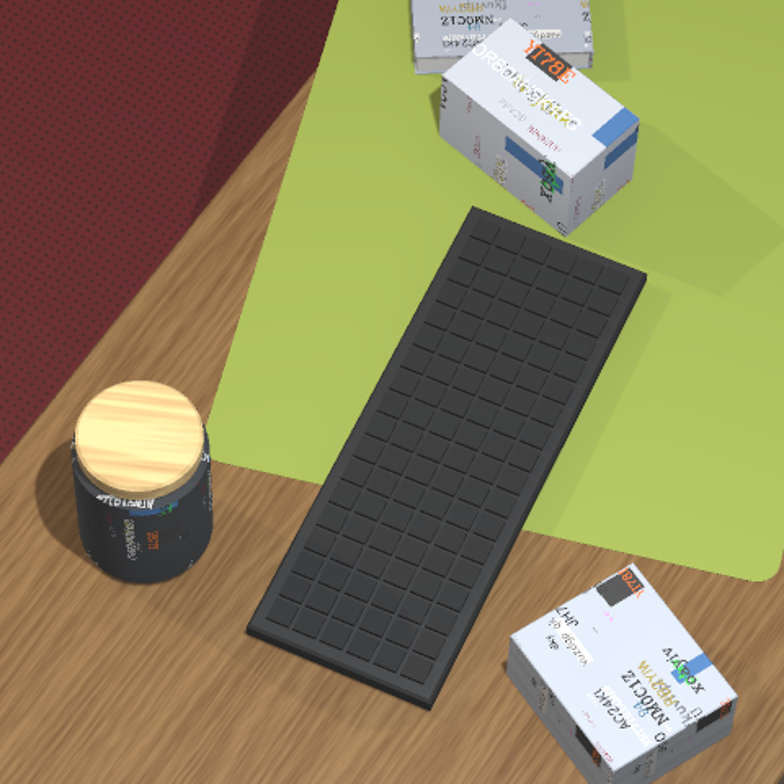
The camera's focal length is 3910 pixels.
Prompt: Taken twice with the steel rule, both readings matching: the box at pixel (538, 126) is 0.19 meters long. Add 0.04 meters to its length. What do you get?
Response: 0.23 meters

